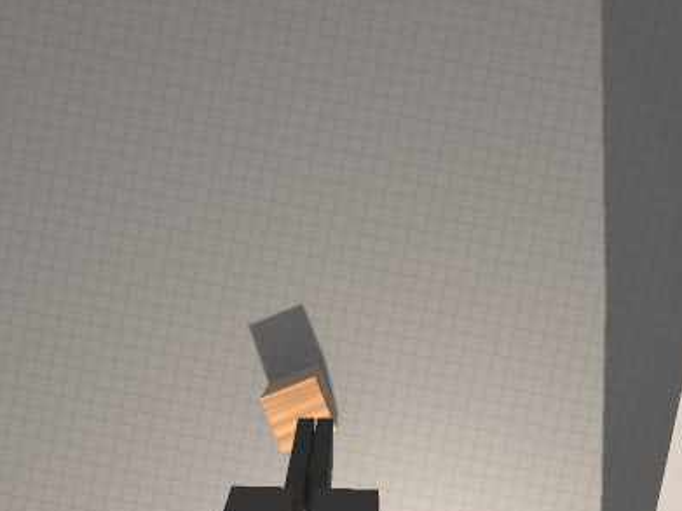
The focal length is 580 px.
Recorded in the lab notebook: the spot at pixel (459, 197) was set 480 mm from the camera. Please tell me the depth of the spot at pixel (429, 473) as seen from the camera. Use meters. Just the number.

0.487

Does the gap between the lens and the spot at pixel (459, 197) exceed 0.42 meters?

yep

